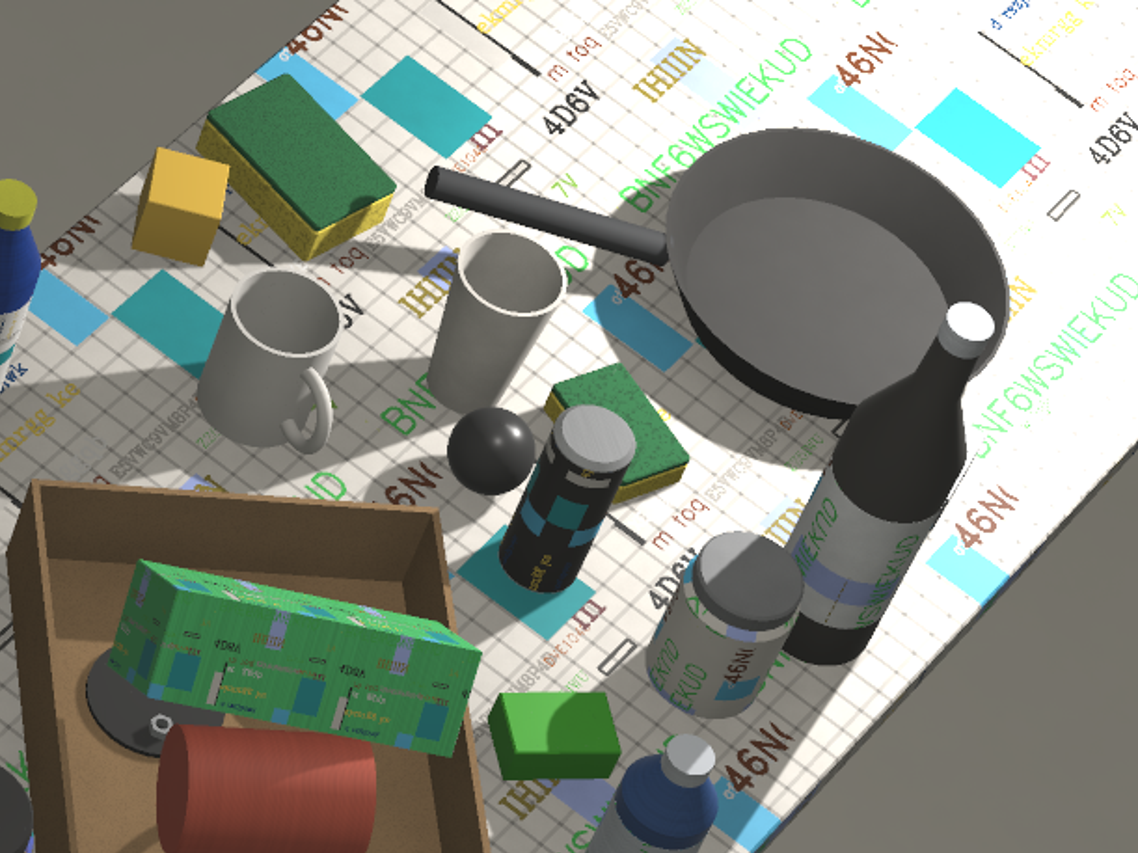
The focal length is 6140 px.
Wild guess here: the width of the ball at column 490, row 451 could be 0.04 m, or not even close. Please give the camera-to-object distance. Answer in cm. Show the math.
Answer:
Real span ≈ 5.6 cm
Opposite edges: (447, 450), (535, 450)
Apparent span = 535 - 447 = 88 px
Depth = focal length * real span / apparent span = 6140 * 5.6 / 88 = 390.7 cm
